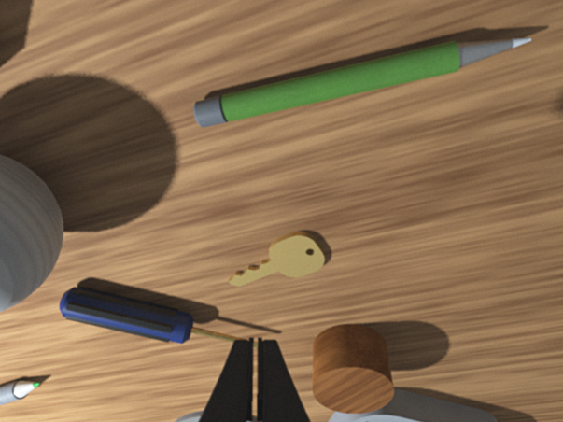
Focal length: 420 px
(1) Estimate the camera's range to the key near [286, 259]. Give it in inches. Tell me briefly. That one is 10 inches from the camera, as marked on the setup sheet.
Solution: The camera is separated from the key near [286, 259] by 10 inches.
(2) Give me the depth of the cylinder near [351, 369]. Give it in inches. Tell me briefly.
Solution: The z-distance from the camera to the cylinder near [351, 369] is 10.4 inches.
